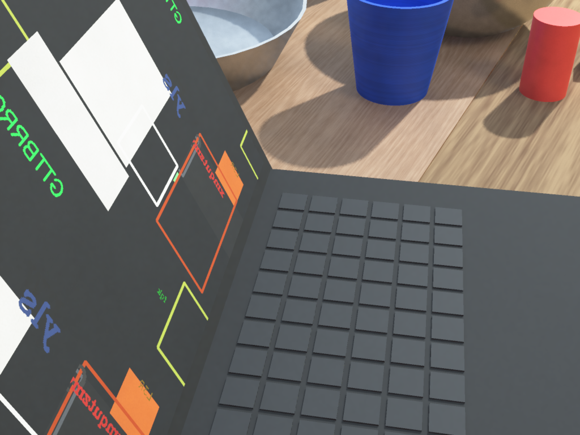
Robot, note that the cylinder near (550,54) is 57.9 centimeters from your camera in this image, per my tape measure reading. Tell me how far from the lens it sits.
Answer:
57.9 centimeters
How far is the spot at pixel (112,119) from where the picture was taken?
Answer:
around 34.4 centimeters
